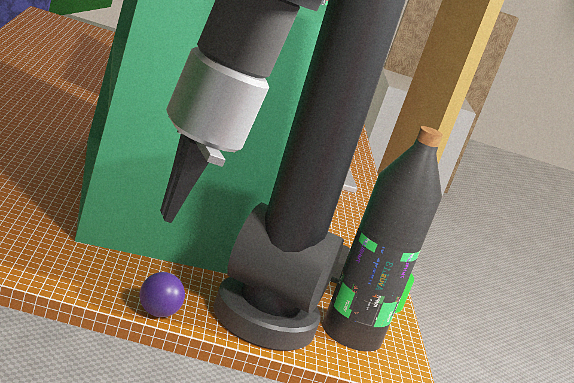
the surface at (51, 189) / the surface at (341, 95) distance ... 57 centimeters
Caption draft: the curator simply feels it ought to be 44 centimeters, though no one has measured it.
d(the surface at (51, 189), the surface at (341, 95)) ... 57 centimeters
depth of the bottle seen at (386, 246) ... 123 centimeters
